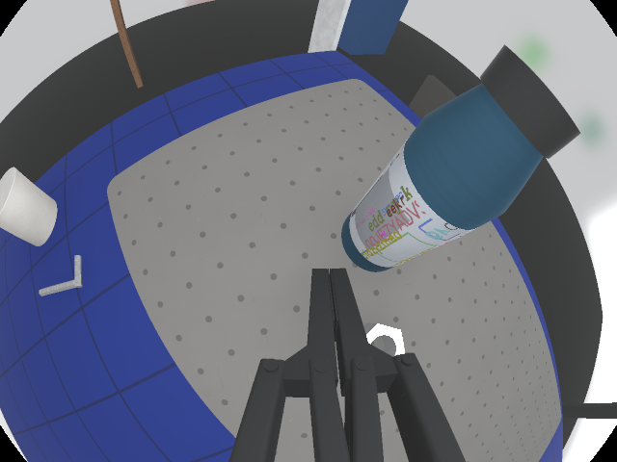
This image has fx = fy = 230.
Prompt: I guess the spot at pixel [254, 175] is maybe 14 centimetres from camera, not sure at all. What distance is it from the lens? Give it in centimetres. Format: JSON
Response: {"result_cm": 13.8}

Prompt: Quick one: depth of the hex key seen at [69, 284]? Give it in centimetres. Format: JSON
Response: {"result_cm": 8.5}

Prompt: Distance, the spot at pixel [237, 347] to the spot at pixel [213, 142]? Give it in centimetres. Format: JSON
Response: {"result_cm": 13.2}

